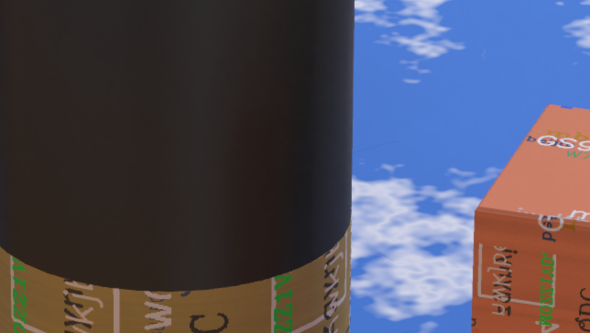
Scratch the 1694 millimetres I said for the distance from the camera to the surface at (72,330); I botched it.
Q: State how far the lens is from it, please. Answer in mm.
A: 1084 millimetres
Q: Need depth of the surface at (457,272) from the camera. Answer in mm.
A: 1445 millimetres
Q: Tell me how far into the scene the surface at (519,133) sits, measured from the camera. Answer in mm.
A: 1542 millimetres
